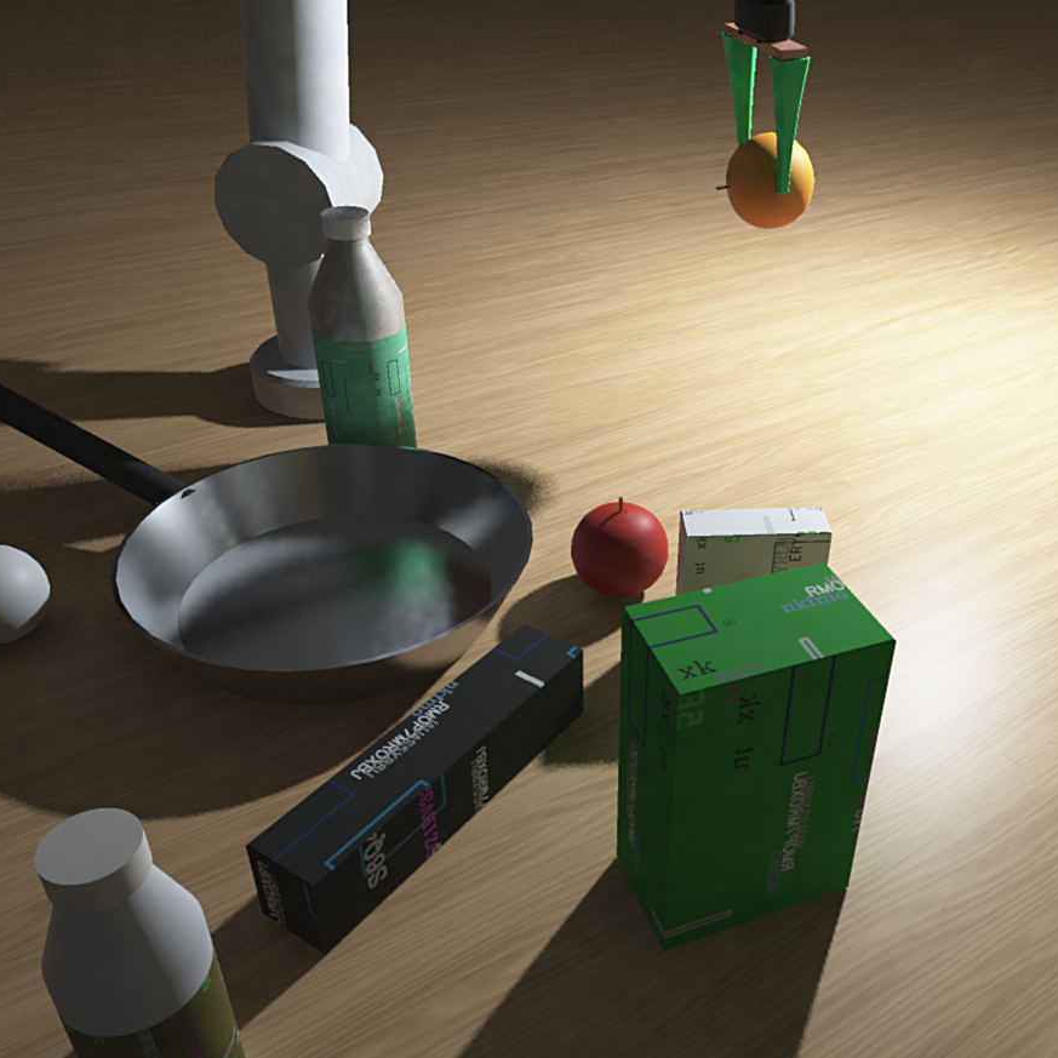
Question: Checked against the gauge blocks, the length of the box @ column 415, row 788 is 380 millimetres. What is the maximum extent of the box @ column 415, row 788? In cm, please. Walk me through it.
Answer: Actual size ≈ 38.0 cm (from the question)
Answer: 38.0 cm
